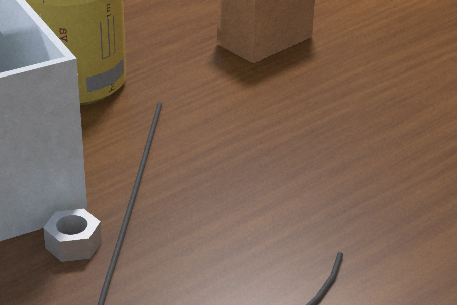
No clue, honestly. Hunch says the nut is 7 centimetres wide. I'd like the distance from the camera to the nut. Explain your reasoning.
Actual size ≈ 3.6 cm
Edge pixels: (44, 238), (100, 232)
Size in pixels = √((100 - 44)² + (238 - 232)²) = 56 px
Focal length ≈ 1130 px
Depth = focal length × actual size / size in pixels = 1130 × 3.6 / 56 = 72.6 cm
